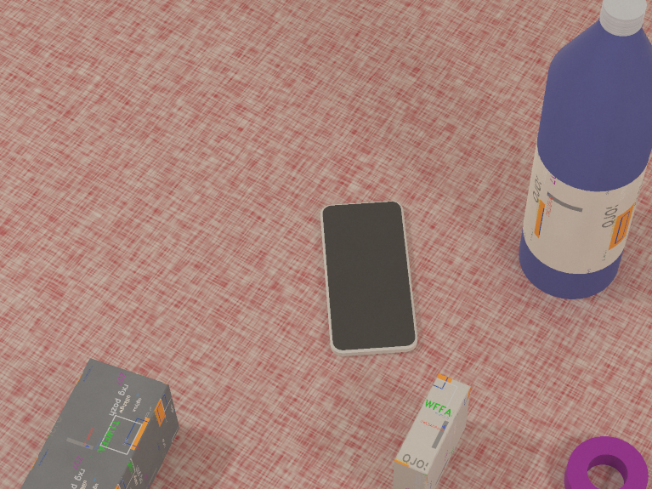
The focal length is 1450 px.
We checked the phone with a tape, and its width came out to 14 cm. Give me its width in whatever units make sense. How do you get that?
True size ≈ 14.0 cm (from the question)
So the width is 14.0 cm.
